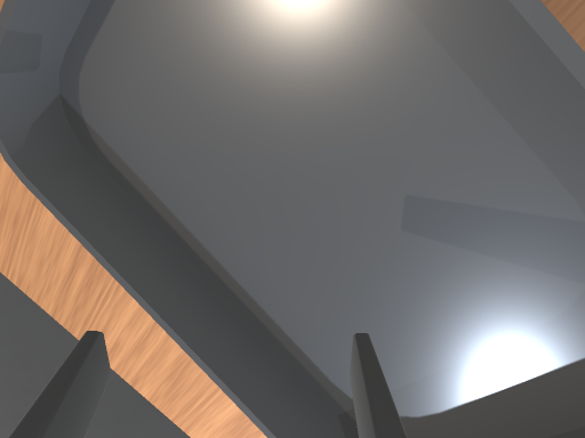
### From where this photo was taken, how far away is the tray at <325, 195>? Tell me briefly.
Around 22.2 cm.

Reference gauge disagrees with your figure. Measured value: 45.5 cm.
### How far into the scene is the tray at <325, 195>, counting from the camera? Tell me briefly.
Using the given value, 45.5 cm.

